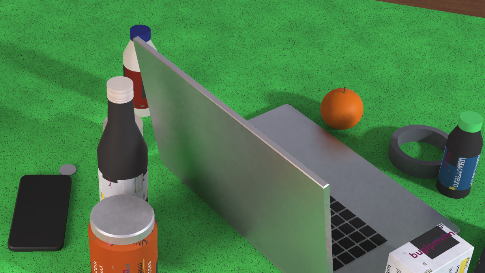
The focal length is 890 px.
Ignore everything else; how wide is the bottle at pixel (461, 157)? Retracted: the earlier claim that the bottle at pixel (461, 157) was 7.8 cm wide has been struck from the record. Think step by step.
Distance: about 118.3 cm
Edge pixels: (444, 150), (479, 159)
Apparent size = sqrt((479 - 444)^2 + (159 - 150)^2) = 36 px
True size = distance * apparent size / focal length = 118.3 * 36 / 890 = 4.8 cm
